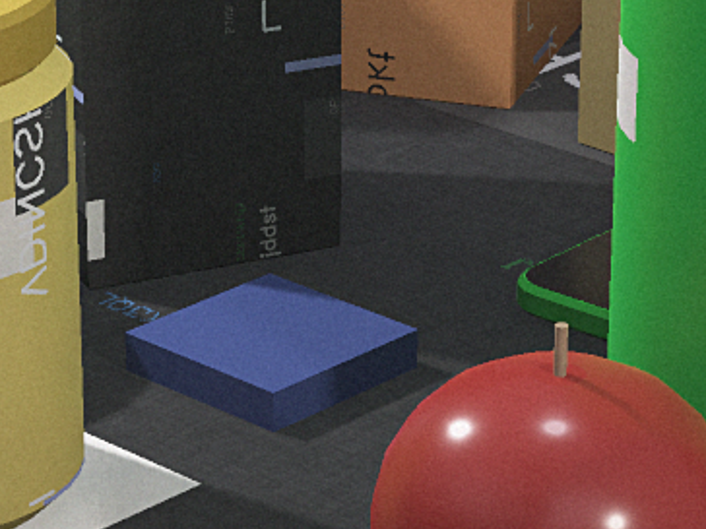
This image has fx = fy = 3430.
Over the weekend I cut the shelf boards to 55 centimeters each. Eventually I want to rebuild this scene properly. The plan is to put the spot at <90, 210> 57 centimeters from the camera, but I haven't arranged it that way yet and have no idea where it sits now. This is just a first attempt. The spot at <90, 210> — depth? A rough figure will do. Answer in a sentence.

Its depth is about 84 centimeters.

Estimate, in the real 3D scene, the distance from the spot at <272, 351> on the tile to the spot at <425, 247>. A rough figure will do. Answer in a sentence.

I get 10 centimeters.

